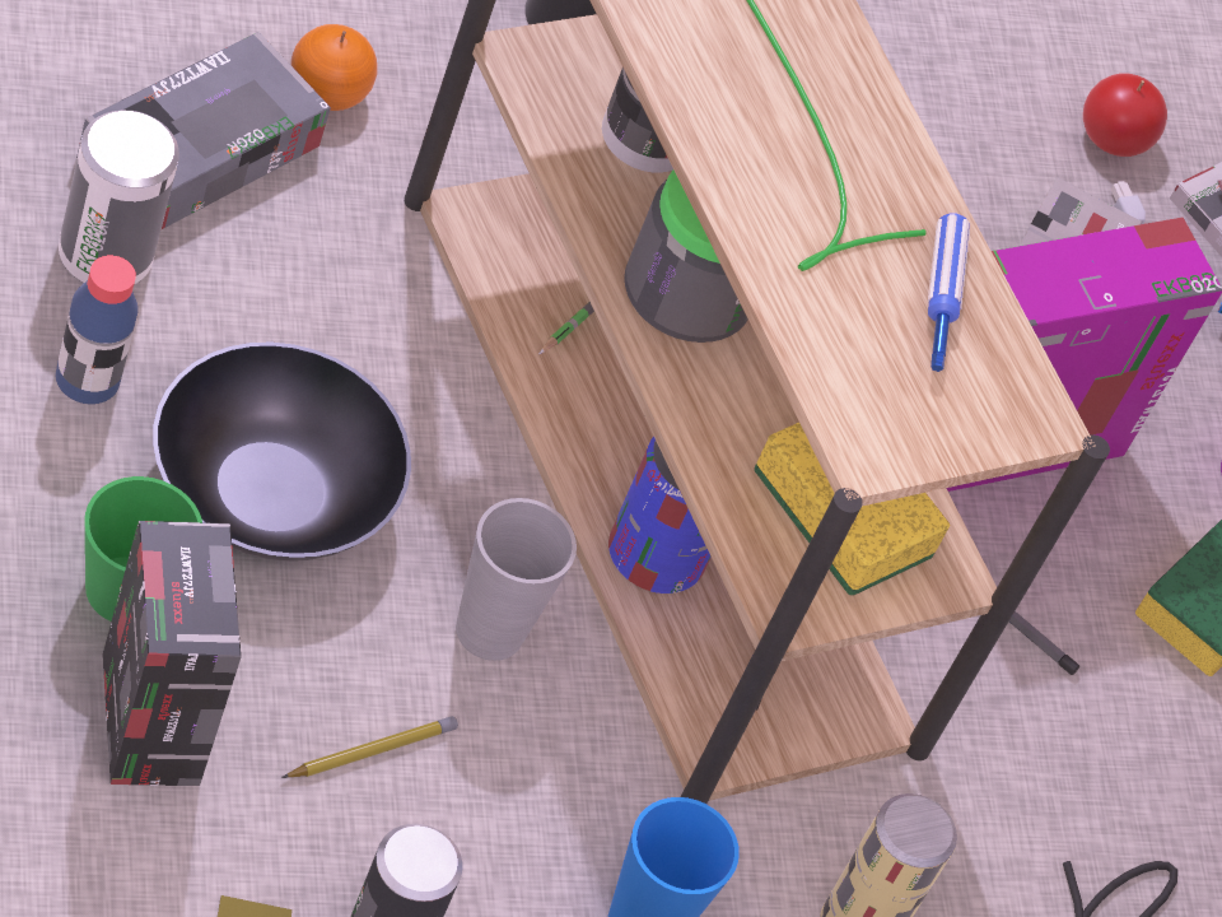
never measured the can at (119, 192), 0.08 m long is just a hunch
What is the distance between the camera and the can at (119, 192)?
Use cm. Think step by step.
Real size ~ 10.0 cm
Edge pixels: (106, 254), (138, 113)
Size in the image = sqrt((138 - 106)**2 + (254 - 113)**2) = 145 px
Focal length ~ 4040 px
Depth = focal length * real size / size in the image = 4040 * 10.0 / 145 = 278.6 cm
